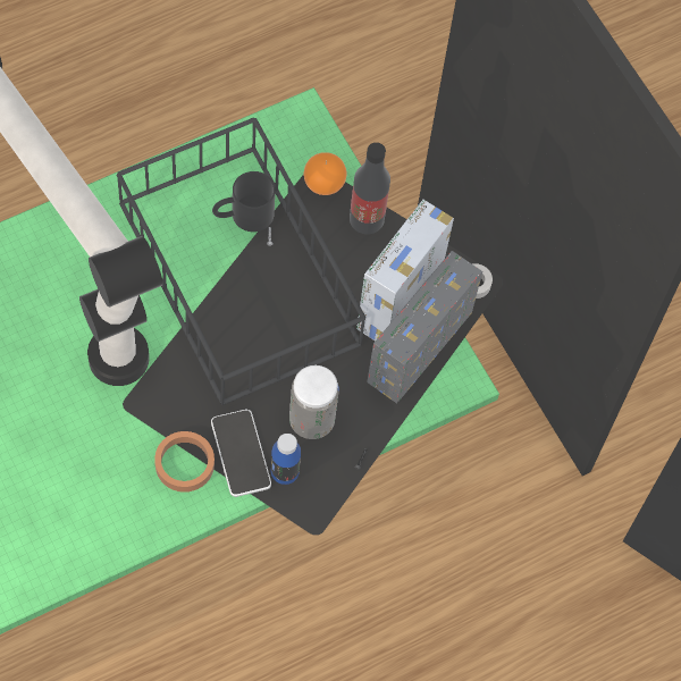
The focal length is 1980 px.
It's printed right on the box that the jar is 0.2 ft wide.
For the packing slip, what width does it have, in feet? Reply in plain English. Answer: 0.2 ft
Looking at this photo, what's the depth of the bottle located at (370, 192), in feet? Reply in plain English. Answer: That's 9.1 ft.
